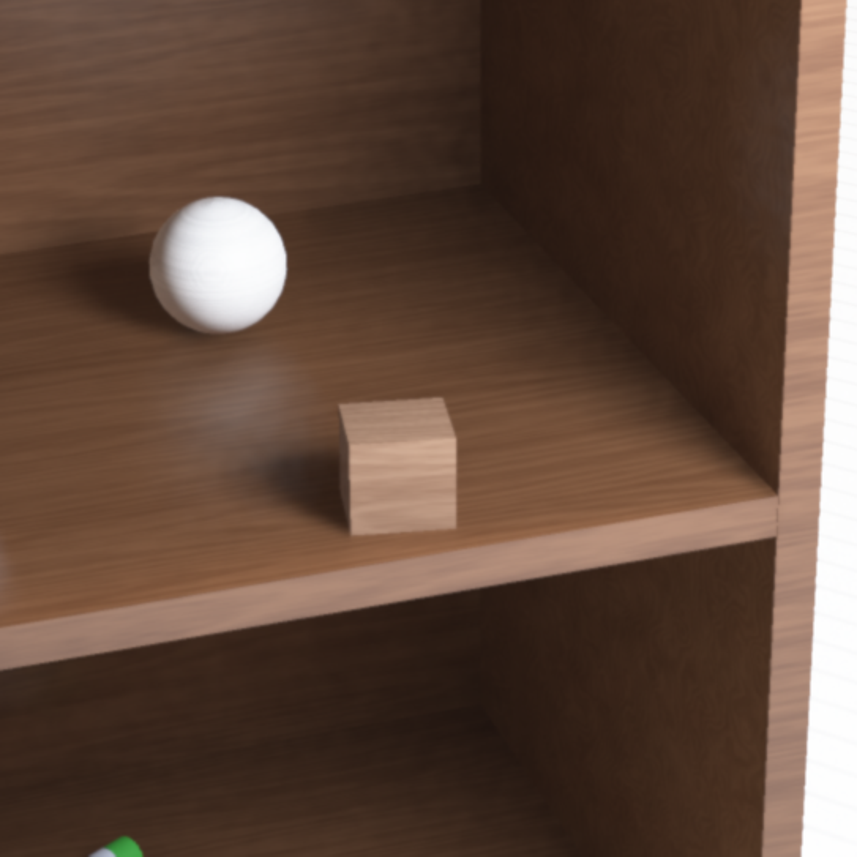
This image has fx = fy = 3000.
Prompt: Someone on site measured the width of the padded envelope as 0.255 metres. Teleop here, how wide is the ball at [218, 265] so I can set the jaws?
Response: Around 0.053 metres

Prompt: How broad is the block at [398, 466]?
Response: Around 0.04 metres

